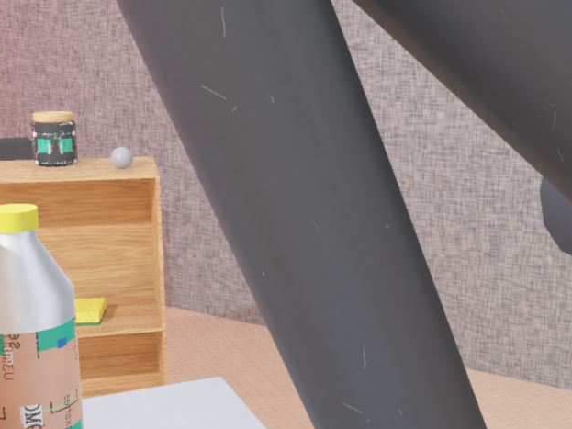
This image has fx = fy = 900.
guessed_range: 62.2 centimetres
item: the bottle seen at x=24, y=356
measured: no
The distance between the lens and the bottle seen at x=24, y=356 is 58.5 centimetres.
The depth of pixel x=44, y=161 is 181 centimetres.
